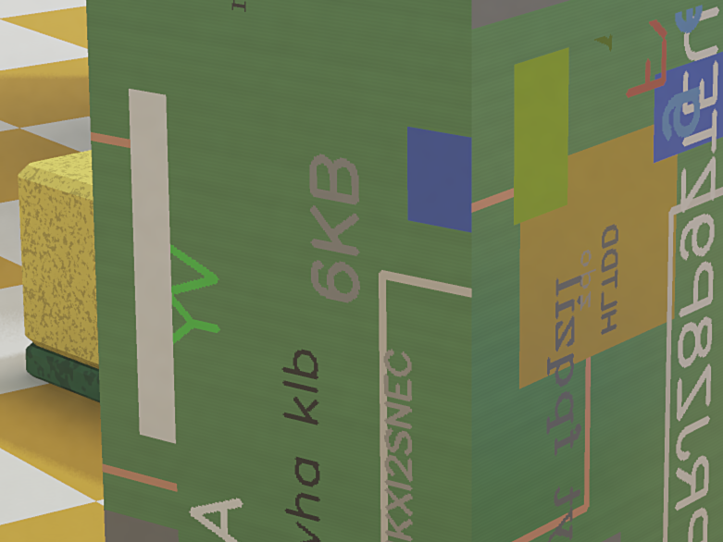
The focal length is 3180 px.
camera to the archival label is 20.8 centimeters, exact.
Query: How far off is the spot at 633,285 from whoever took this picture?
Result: The camera is separated from the spot at 633,285 by 39.8 centimeters.
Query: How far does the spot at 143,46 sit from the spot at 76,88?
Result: Measured point to point, the spot at 76,88 and the spot at 143,46 are 43.6 centimeters apart.
